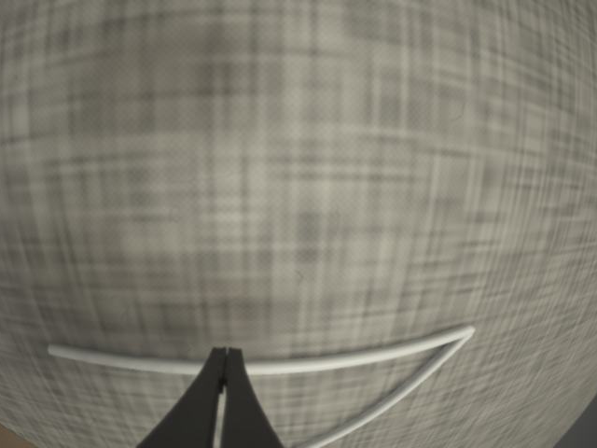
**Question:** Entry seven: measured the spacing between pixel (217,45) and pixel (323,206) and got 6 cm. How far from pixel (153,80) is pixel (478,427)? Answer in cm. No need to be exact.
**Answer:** 31

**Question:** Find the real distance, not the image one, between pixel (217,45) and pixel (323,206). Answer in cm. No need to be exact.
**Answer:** 6

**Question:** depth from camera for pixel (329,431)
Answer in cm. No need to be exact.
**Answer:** 14

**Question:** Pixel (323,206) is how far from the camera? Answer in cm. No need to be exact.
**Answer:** 10

